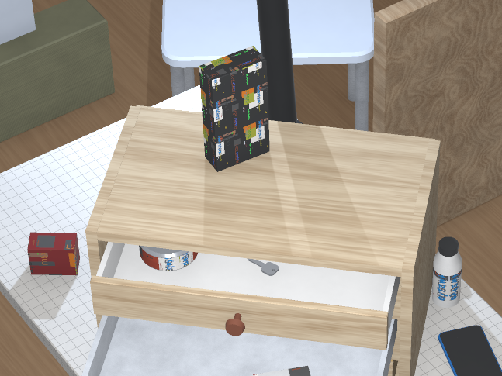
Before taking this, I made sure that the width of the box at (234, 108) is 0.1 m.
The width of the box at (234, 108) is 0.1 m.
